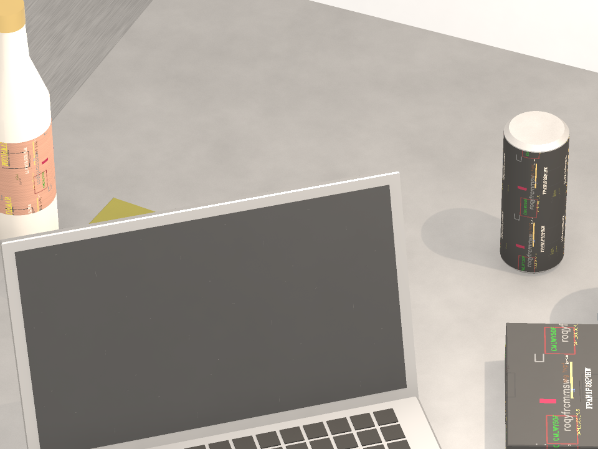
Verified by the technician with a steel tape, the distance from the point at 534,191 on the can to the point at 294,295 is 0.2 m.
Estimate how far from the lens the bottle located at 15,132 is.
It's 2.29 m away.
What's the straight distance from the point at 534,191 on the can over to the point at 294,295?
Straight line: 0.2 m.
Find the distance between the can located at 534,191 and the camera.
It's 2.29 m away.
